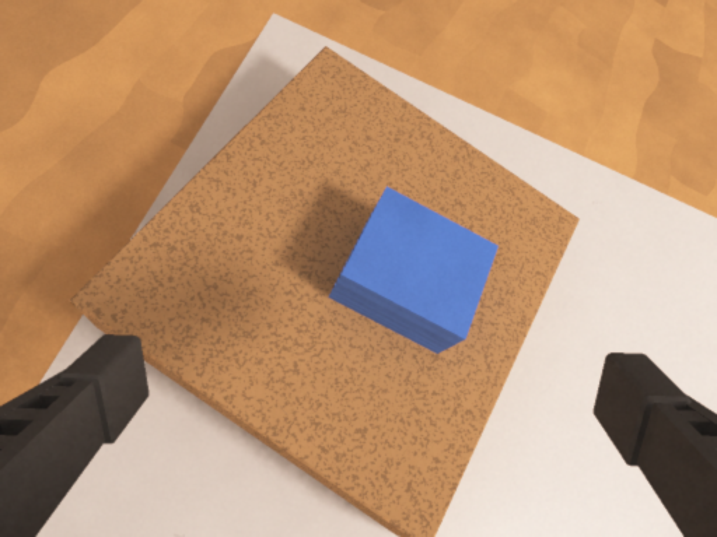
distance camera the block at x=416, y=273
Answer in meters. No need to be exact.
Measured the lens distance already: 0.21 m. 0.21 m
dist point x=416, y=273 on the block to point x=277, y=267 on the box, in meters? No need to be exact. 0.07 m
